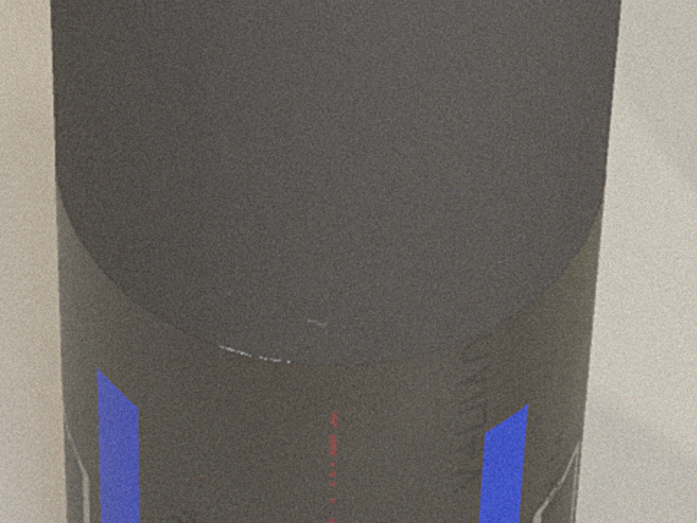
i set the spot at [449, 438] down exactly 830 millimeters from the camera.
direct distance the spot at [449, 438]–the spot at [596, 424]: 168 millimeters
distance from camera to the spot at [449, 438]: 830 millimeters
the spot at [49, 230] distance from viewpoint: 1022 millimeters
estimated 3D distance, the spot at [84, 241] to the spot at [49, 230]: 201 millimeters
